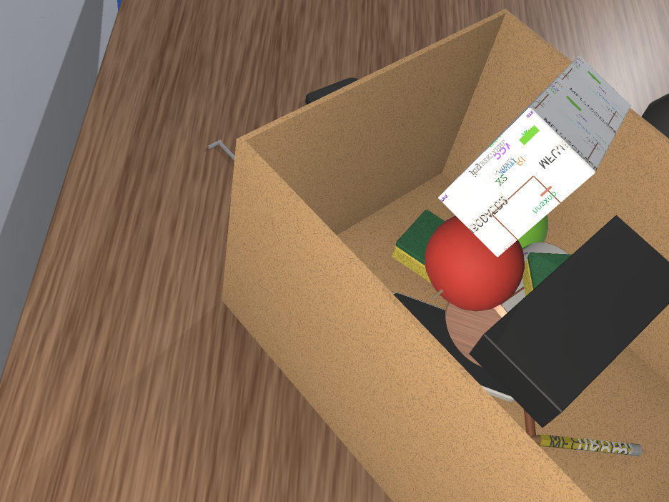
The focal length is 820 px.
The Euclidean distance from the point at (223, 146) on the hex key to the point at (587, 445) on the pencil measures 47.1 centimetres.
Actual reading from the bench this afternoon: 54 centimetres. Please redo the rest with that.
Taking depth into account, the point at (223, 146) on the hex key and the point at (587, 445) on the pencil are 54 centimetres apart.
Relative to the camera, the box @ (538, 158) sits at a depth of 61.6 centimetres.
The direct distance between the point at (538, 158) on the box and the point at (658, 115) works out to 39.9 centimetres.
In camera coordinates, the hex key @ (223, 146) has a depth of 101.3 centimetres.
